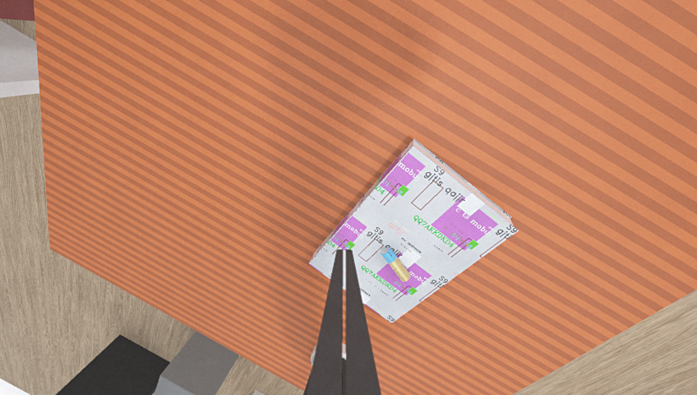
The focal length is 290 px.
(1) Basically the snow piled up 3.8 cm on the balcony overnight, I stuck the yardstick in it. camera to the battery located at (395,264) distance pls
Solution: 38 cm
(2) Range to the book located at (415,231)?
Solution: 36.8 cm
